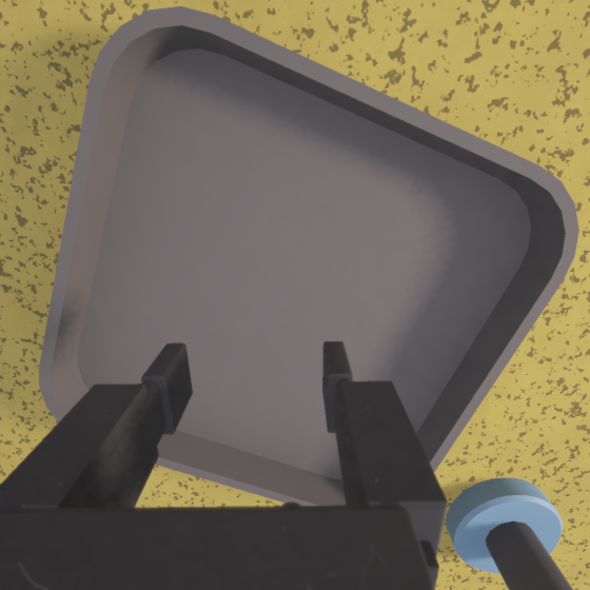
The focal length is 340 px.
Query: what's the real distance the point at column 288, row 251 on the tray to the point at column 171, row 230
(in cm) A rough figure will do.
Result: Close to 8 cm.
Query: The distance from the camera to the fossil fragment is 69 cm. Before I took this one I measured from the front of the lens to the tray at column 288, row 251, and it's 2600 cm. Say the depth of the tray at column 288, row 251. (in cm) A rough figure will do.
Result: That 2600 cm doesn't fit this picture. I'd estimate 22 cm.
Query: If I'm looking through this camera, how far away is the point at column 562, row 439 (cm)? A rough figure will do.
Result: Close to 28 cm.
